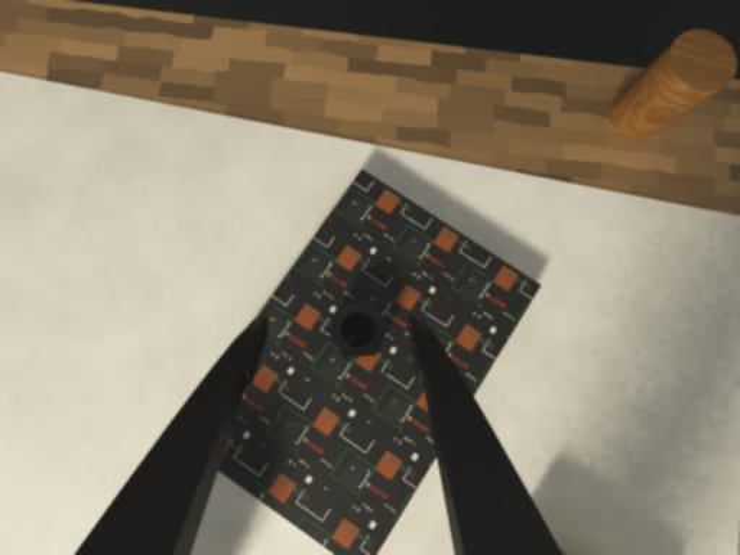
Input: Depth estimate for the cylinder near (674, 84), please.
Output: 0.305 m.
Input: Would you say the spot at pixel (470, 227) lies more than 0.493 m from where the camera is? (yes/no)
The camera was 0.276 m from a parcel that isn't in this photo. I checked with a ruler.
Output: No.
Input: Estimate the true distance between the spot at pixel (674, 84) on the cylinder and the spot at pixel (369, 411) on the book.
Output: 0.319 m.
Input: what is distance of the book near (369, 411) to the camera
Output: 0.317 m.
